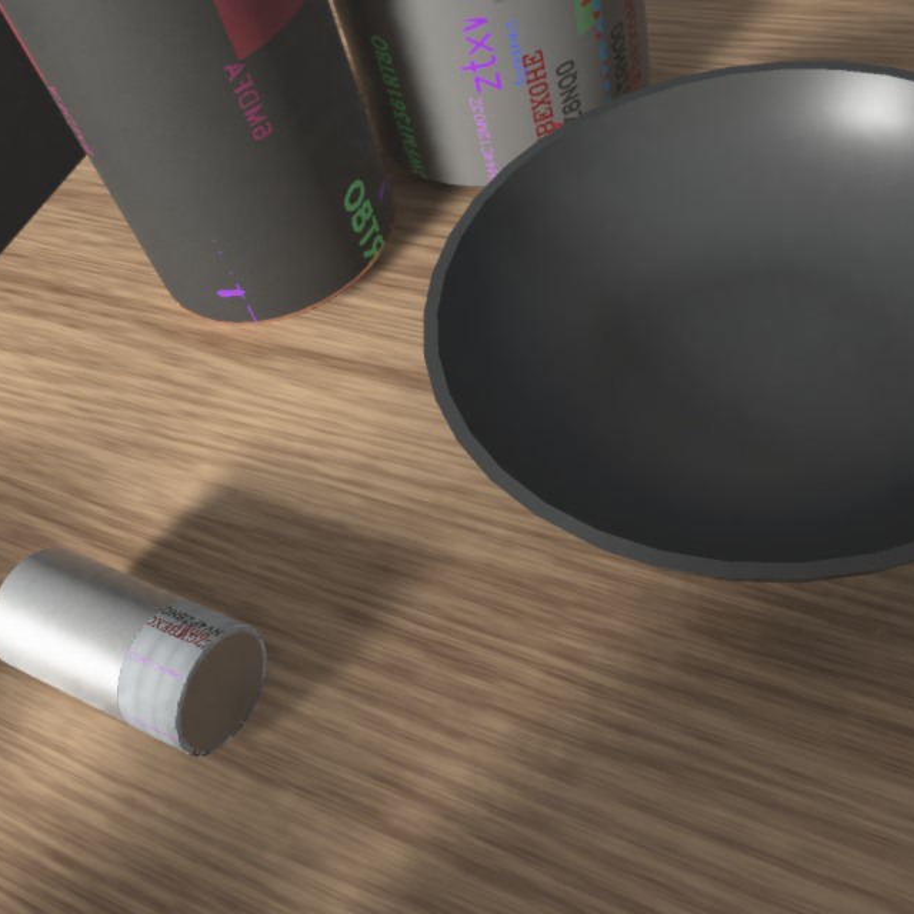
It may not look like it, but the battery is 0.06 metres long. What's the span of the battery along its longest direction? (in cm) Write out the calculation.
Real size ≈ 6.0 cm (from the question)
There's nothing to calculate: the length is 6.0 cm.
